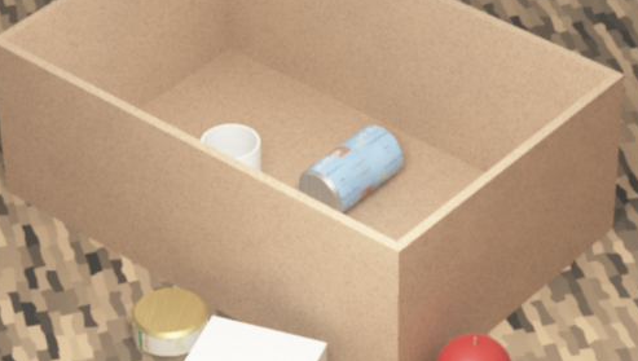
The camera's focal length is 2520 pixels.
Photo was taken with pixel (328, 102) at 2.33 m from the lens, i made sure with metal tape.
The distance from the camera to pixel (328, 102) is 2.33 m.
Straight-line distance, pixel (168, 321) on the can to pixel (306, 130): 0.31 m.
